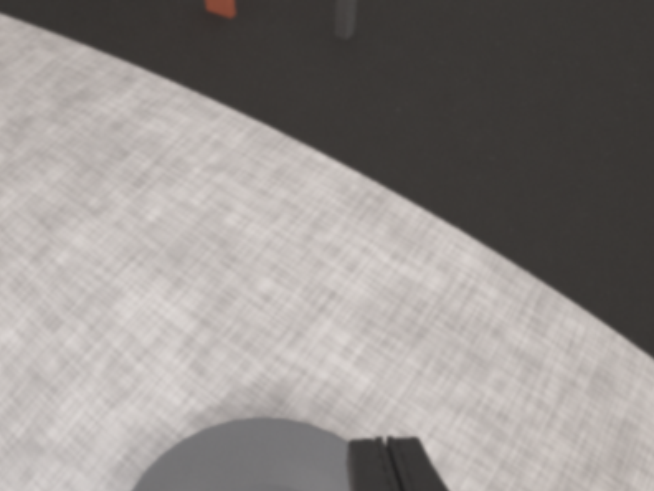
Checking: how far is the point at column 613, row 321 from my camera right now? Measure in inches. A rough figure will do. 53 inches
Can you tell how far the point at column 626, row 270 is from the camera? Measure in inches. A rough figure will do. 57 inches
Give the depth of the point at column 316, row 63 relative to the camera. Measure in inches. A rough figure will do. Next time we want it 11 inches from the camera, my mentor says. 72 inches
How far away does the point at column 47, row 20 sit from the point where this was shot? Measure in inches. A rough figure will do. 79 inches
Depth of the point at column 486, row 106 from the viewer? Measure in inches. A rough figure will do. 70 inches
